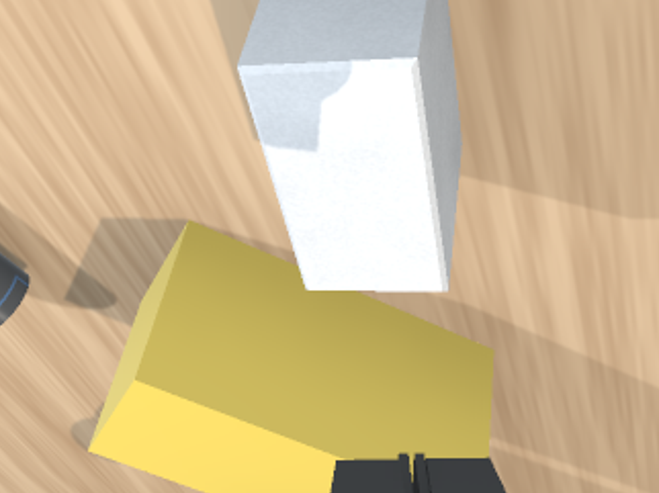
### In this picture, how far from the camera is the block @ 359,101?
14.3 centimeters

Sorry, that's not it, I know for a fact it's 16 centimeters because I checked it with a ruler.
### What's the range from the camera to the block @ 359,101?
16 centimeters

